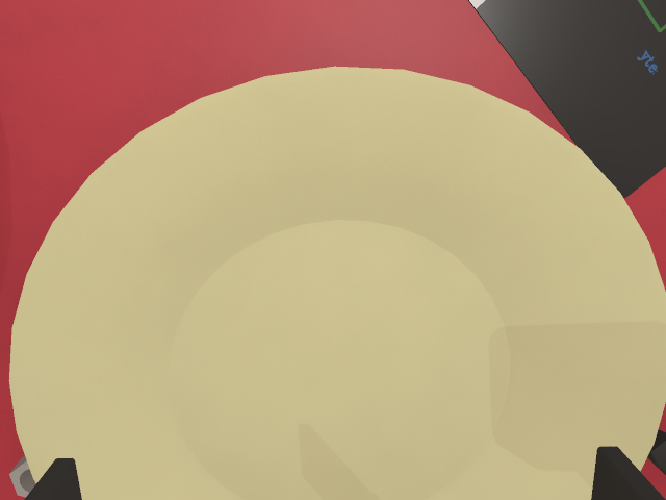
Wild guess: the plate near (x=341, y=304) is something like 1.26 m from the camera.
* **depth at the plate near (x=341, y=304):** 0.17 m.
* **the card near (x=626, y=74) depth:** 0.159 m.
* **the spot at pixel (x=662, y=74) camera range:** 0.159 m.
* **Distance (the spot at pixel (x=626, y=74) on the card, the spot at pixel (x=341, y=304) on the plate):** 0.113 m.
